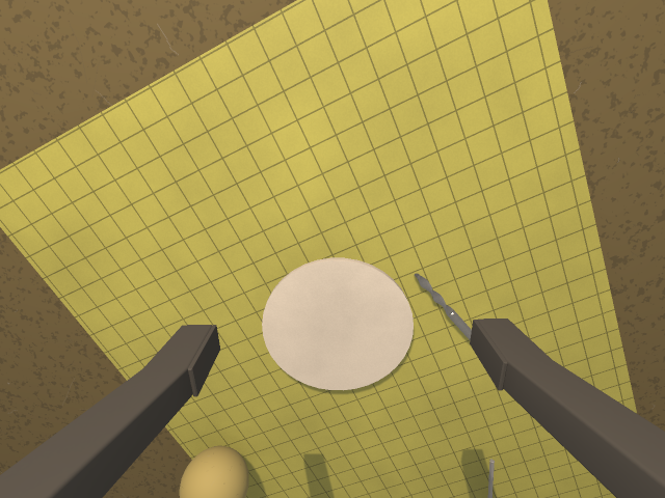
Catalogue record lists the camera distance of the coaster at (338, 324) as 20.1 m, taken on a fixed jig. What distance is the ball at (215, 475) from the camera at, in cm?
Around 20.9 cm.
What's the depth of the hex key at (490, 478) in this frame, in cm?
Around 24.4 cm.
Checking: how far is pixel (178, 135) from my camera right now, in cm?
Around 17 cm.
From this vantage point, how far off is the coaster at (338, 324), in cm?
20.1 m can't be right. It looks like about 20.1 cm.
